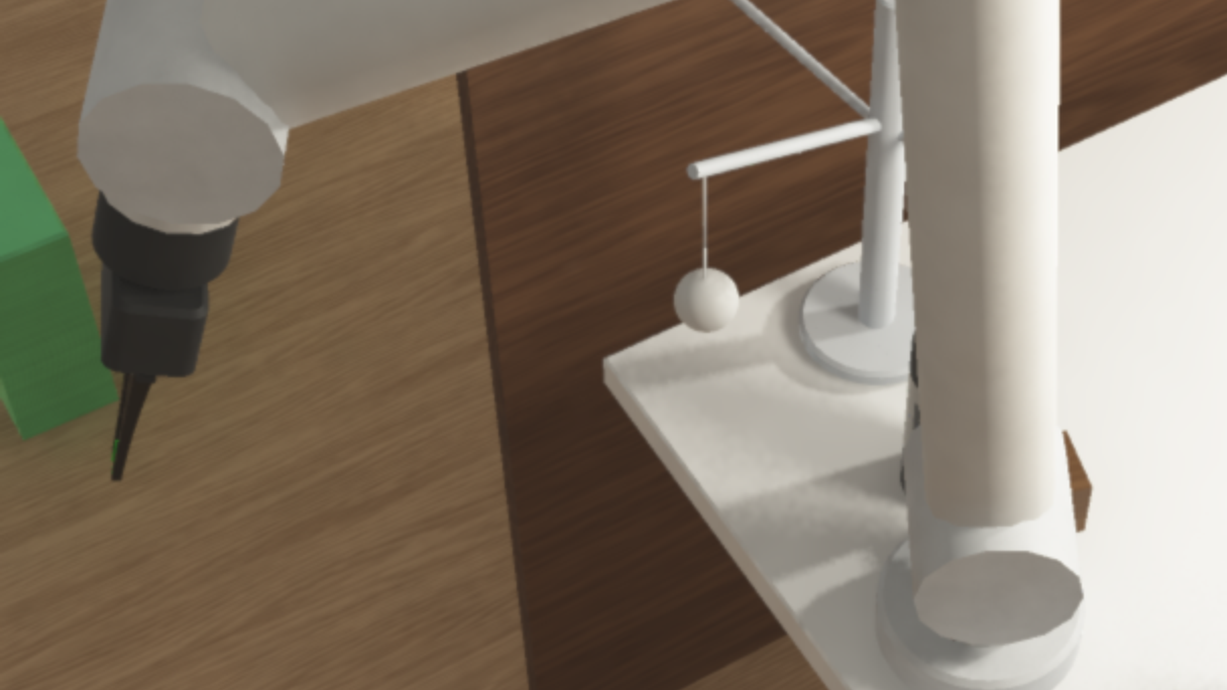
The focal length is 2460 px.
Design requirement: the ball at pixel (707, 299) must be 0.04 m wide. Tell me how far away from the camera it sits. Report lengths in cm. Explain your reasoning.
True span ≈ 3.8 cm
Edge pixels: (675, 300), (737, 300)
Apparent span = 737 - 675 = 62 px
Distance = focal length · true span / apparent span = 2460 · 3.8 / 62 = 150.8 cm
